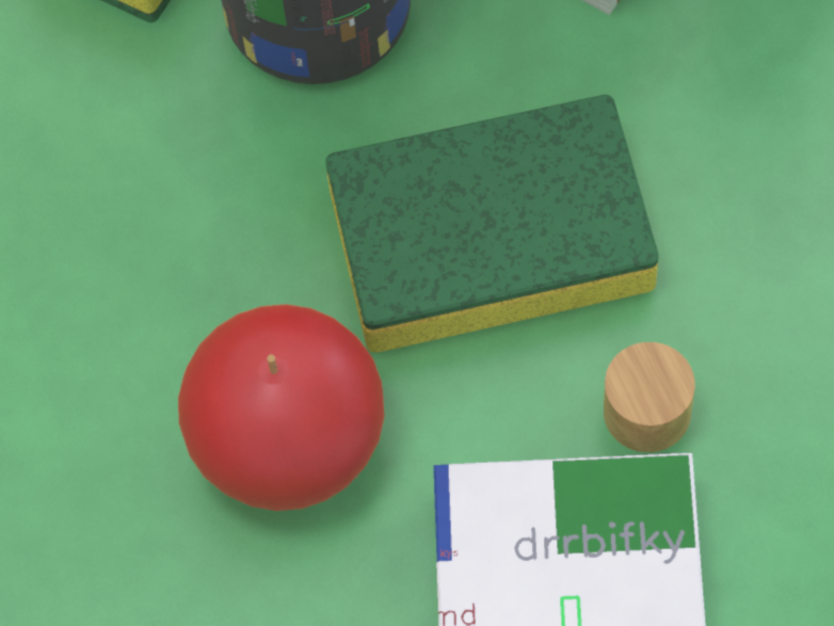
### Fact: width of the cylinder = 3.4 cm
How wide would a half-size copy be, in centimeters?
1.7

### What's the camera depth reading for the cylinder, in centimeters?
111.1

